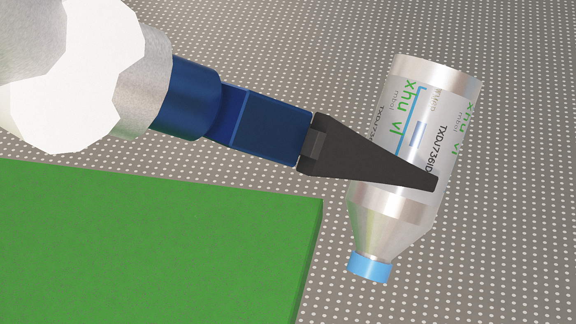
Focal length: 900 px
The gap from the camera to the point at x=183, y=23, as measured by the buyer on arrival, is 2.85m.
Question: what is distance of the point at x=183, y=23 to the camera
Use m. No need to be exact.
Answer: The point at x=183, y=23 has a depth from the camera of 2.85m.

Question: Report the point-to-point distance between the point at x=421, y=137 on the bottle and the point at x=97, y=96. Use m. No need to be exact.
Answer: The Euclidean distance from the point at x=421, y=137 on the bottle to the point at x=97, y=96 measures 0.23m.

